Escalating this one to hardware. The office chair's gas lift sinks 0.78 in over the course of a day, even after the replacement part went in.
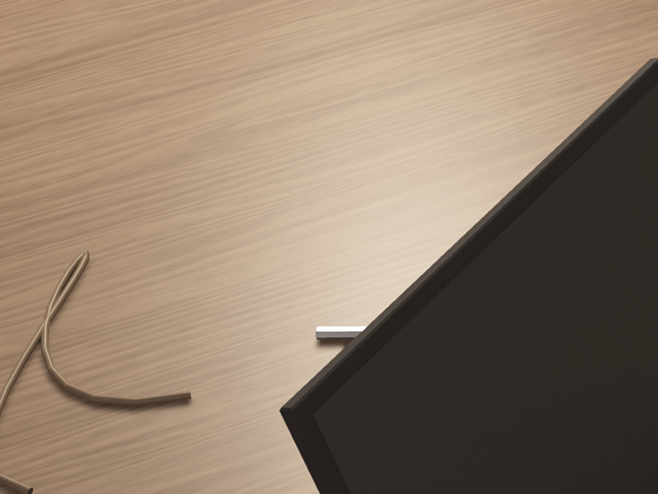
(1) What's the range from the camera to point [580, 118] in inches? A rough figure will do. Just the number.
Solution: 56
